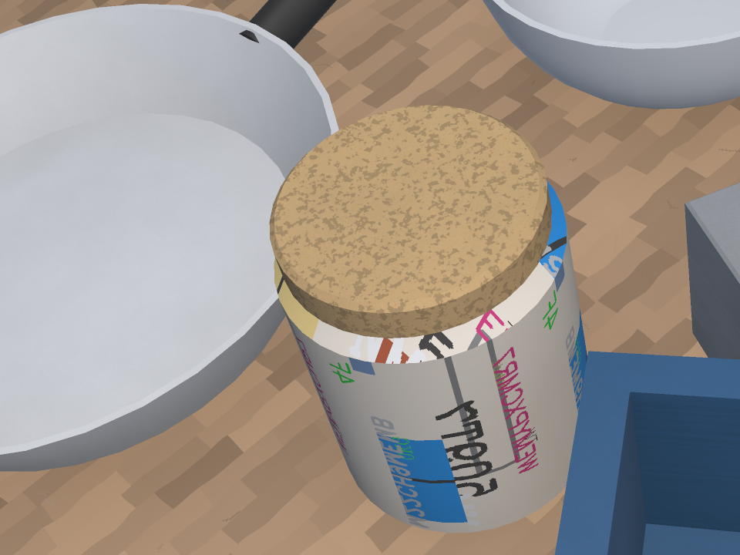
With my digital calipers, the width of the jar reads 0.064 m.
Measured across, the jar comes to 0.064 m.
